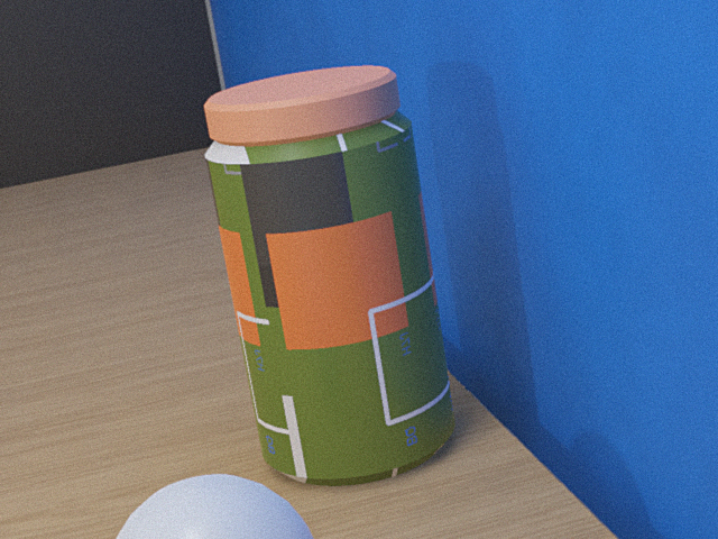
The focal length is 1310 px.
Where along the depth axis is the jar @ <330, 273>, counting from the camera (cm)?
46.2

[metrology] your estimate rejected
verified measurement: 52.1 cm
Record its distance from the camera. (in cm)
52.1

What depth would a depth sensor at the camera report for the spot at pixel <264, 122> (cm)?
51

